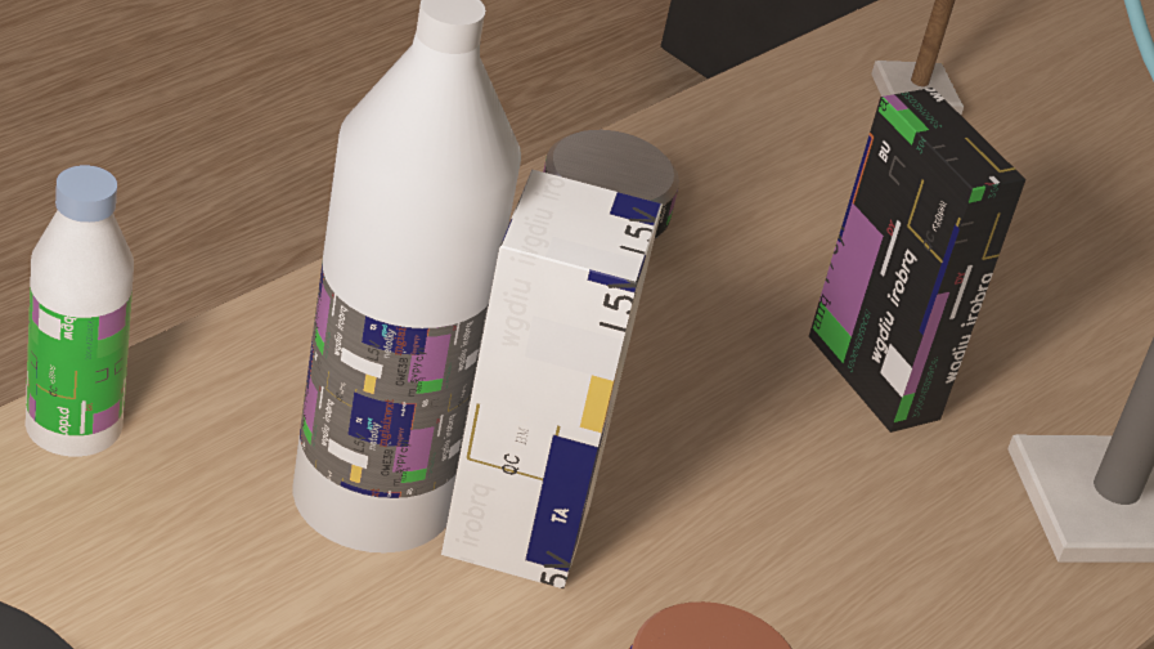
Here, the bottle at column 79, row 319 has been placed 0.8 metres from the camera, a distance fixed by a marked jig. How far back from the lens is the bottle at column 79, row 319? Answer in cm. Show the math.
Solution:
Distance ≈ 80.0 cm, as given
So the depth is 80.0 cm.
